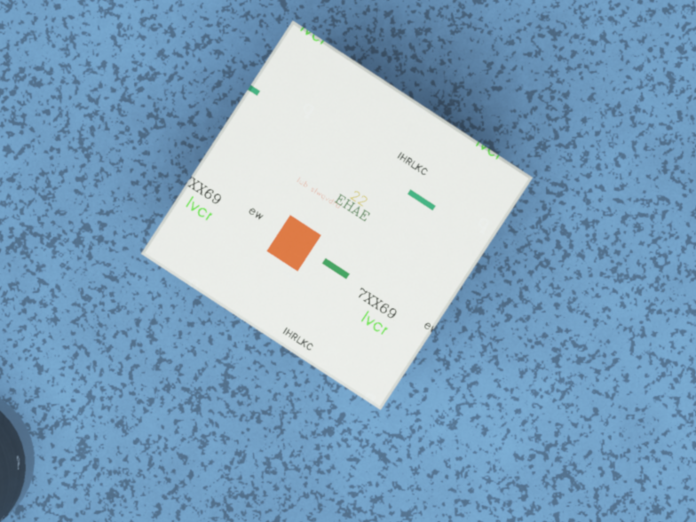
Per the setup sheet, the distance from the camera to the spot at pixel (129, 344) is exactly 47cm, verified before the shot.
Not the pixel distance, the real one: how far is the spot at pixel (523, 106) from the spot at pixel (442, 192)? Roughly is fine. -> ~11cm
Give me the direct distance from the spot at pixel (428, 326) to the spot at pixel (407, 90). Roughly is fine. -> ~12cm
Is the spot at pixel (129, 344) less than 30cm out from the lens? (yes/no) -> no
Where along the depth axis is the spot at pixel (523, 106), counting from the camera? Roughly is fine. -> ~47cm
